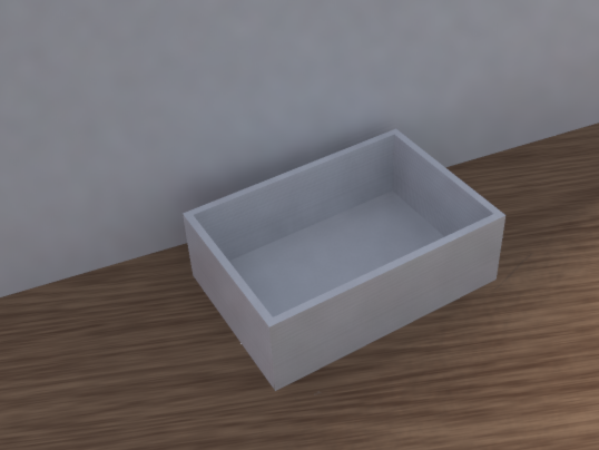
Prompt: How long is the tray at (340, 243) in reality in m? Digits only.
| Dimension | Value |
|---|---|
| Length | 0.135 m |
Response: 0.135

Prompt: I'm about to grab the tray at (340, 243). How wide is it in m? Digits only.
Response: 0.095

